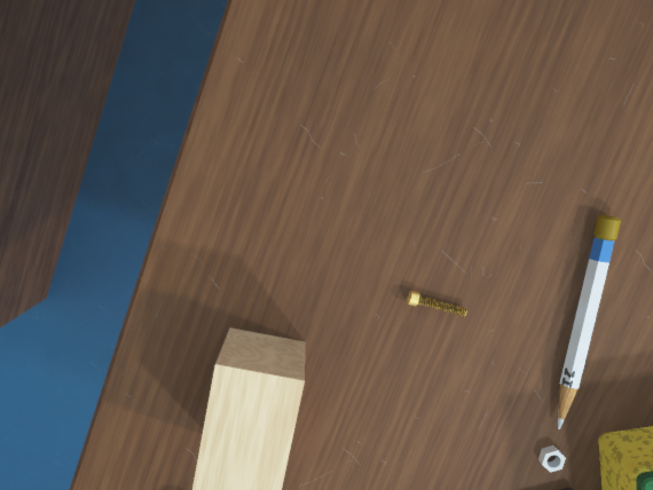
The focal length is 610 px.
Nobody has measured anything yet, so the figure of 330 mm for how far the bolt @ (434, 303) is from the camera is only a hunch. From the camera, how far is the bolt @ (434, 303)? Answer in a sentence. The camera sees the bolt @ (434, 303) at a depth of 263 mm.
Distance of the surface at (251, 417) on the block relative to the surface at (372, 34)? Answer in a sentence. The Euclidean distance from the surface at (251, 417) on the block to the surface at (372, 34) measures 159 mm.
